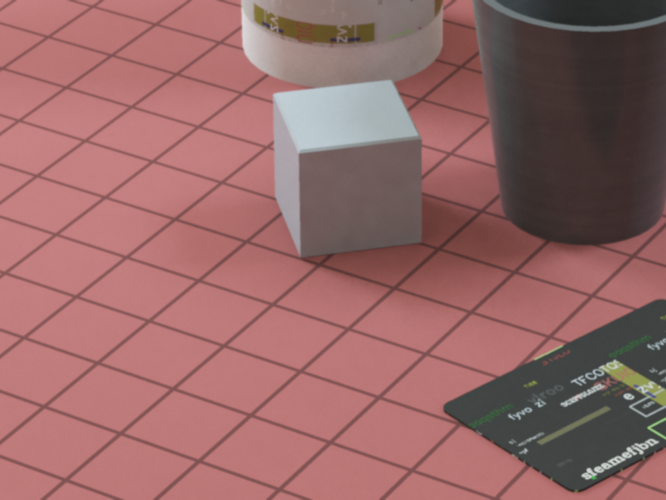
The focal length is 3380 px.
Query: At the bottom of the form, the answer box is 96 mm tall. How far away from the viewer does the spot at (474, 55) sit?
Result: Close to 1098 mm.
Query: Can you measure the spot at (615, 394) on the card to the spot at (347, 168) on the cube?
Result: Roughly 109 mm.
